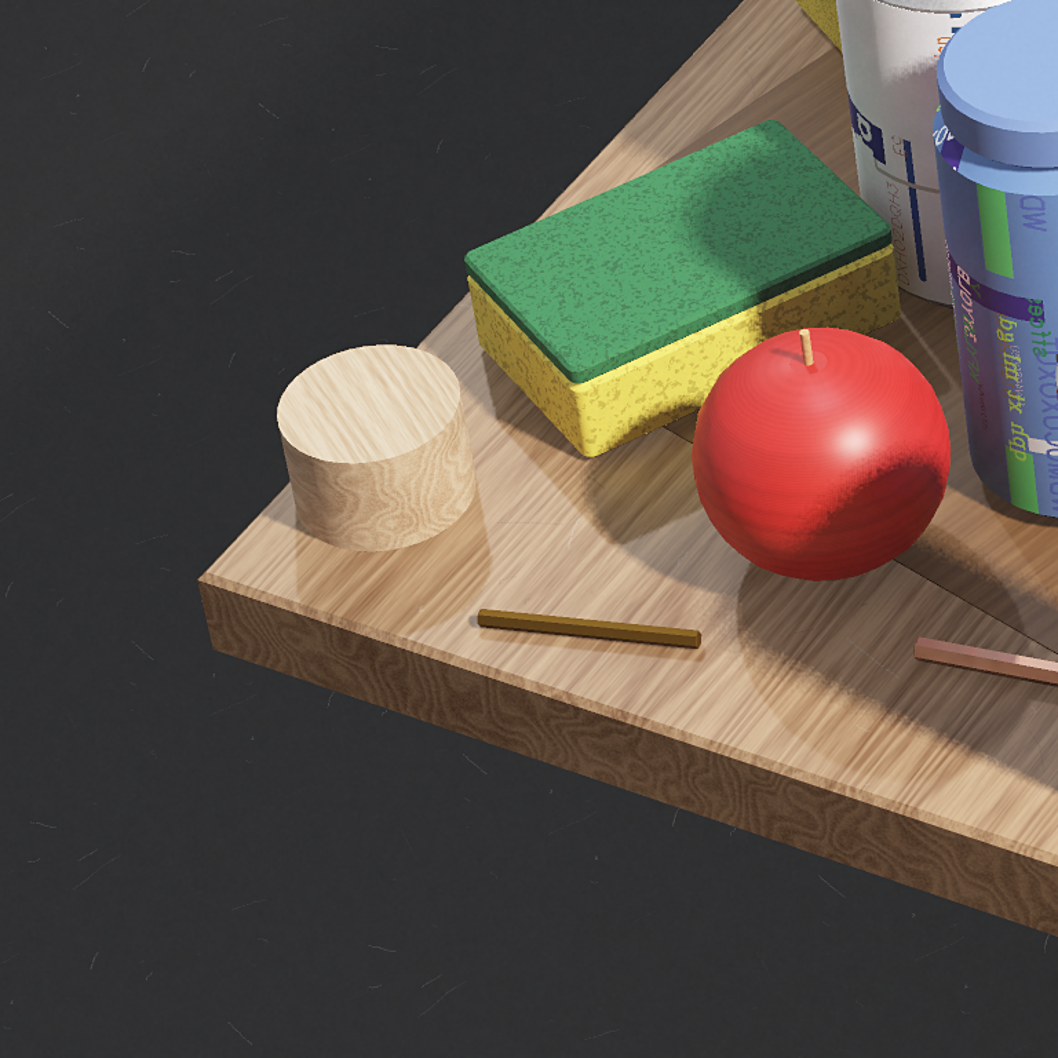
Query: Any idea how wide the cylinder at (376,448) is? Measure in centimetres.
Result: 5
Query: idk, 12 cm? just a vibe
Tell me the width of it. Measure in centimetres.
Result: 5
